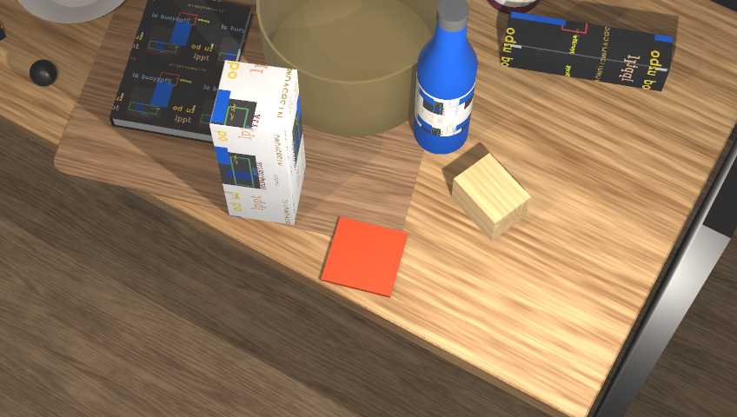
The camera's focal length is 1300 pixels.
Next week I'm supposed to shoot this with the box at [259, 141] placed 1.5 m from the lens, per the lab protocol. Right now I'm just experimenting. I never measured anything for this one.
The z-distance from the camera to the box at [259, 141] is 1.2 m.
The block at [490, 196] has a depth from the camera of 1.3 m.
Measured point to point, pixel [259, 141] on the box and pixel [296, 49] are 0.3 m apart.
